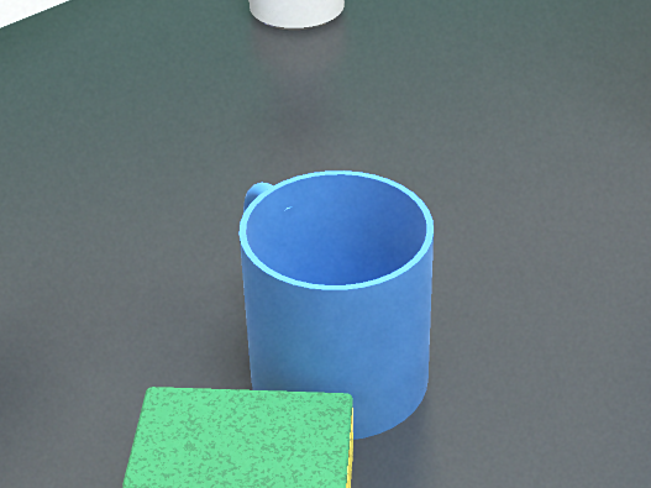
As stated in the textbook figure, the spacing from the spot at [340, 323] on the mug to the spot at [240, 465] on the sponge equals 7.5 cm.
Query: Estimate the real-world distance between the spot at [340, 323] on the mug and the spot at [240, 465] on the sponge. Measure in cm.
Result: 7.5 cm
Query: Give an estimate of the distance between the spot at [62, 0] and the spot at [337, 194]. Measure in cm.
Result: Approx. 190.1 cm
